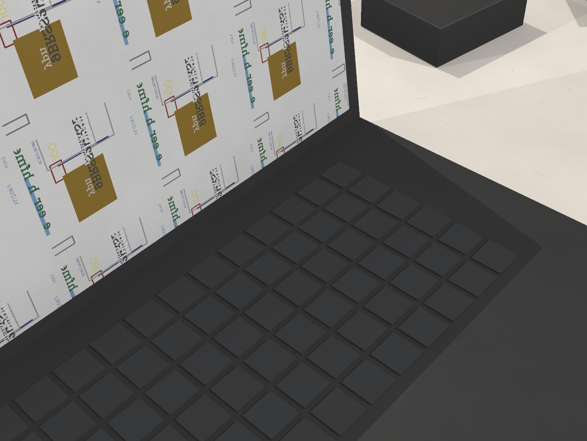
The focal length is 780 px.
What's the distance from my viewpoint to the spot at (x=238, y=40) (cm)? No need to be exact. 37 centimeters.
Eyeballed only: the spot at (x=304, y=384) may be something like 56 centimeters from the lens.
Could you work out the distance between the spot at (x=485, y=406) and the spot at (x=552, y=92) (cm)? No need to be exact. 25 centimeters.
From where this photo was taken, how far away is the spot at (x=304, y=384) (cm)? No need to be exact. 32 centimeters.
